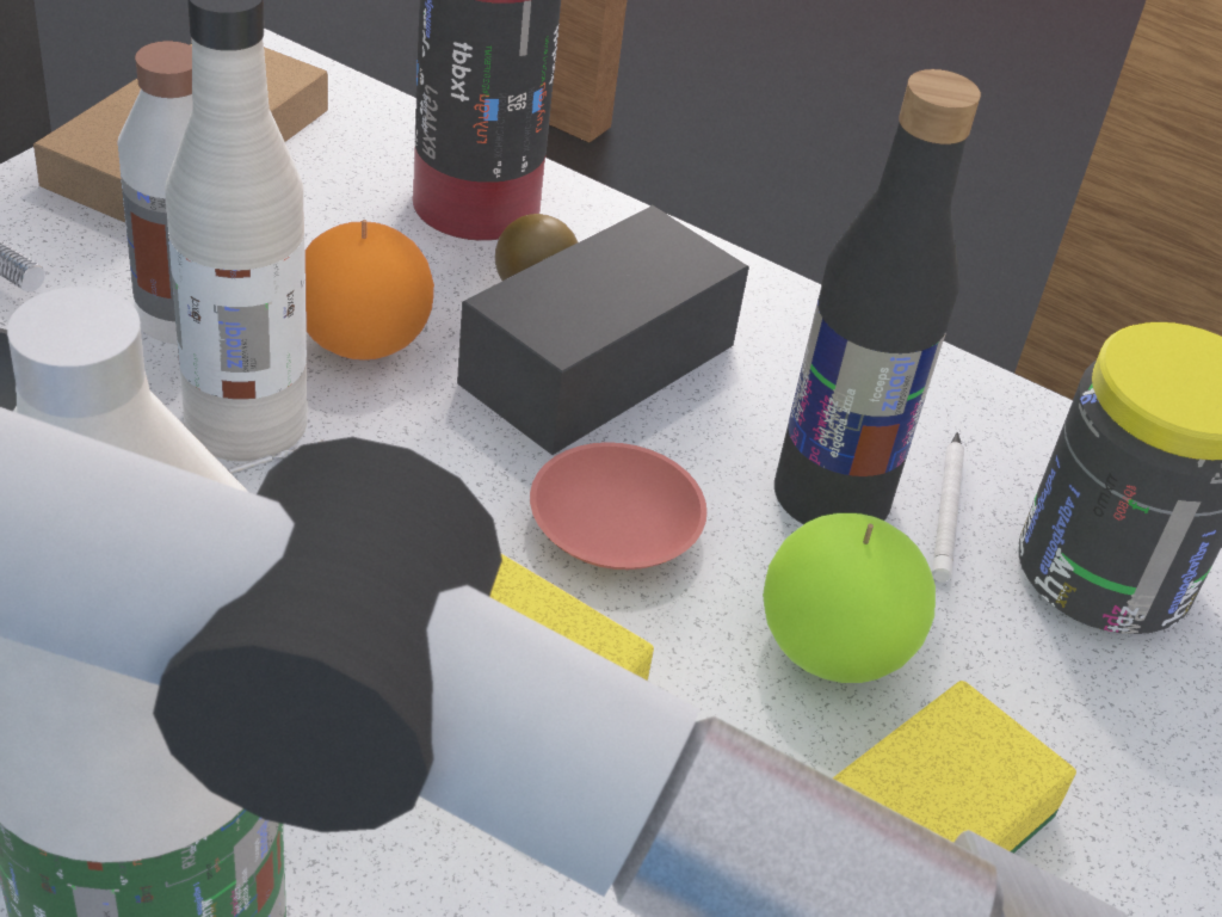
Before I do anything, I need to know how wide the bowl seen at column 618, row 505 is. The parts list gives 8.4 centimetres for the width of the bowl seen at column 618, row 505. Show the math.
Actual size = 8.4 cm (your figure)
No estimate is needed, so the answer is 8.4 cm.
